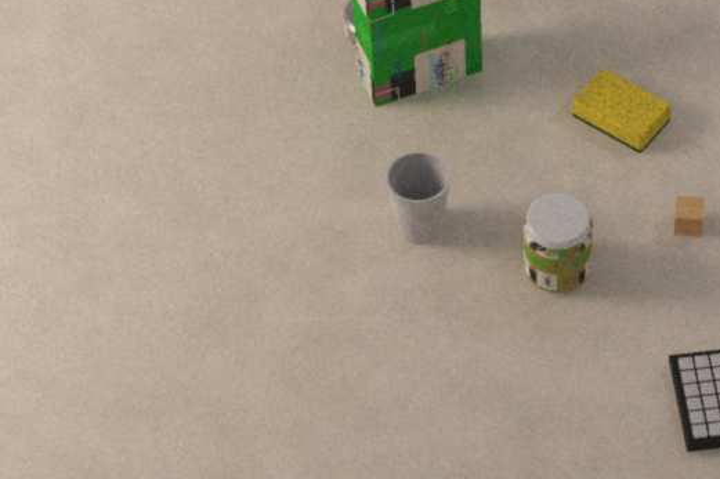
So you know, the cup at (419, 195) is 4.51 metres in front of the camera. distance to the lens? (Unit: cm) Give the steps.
Depth ≈ 451.0 cm, as given
There's nothing to calculate: the depth is 451.0 cm.
